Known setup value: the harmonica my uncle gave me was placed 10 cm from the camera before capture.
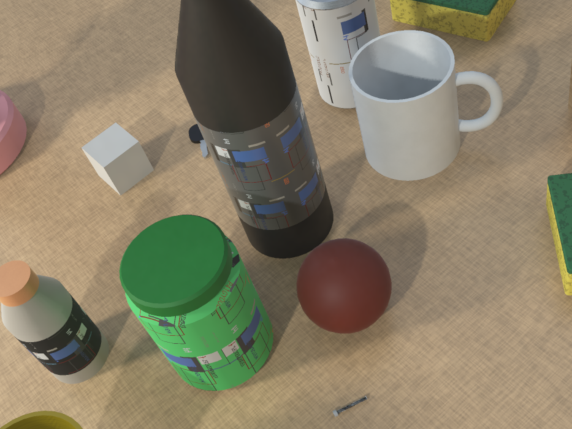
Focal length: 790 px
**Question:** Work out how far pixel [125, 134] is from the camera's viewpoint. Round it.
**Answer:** 72 cm

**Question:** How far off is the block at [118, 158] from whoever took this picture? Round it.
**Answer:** 71 cm

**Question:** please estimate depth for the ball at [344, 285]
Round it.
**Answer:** 54 cm

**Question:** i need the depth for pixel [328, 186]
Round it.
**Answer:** 68 cm

